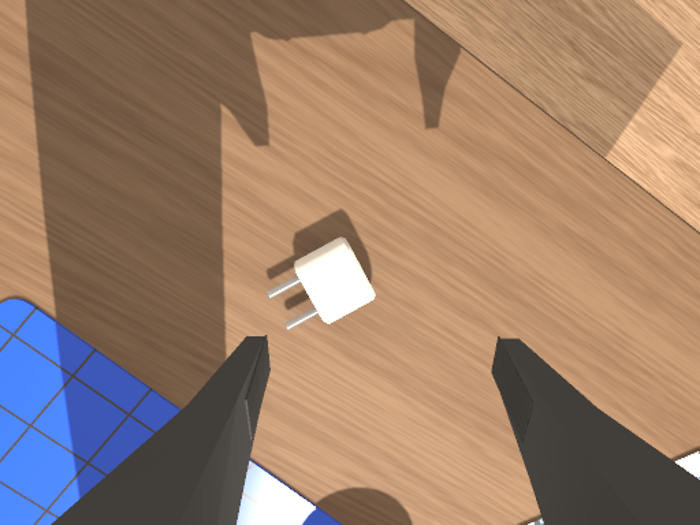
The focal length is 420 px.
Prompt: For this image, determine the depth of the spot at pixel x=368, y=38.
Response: 8.4 inches

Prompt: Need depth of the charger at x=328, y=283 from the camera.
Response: 8.2 inches

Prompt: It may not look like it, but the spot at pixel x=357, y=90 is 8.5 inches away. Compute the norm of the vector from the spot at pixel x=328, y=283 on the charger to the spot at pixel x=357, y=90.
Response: 3.9 inches

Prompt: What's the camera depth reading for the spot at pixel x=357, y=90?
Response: 8.5 inches

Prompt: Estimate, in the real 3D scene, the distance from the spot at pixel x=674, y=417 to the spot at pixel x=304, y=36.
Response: 12.3 inches

